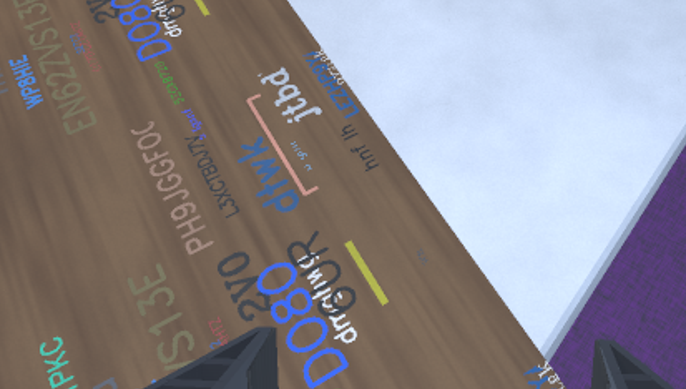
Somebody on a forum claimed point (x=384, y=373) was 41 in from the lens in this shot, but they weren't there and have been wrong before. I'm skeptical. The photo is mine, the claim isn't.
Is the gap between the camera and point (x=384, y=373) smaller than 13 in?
Yes.
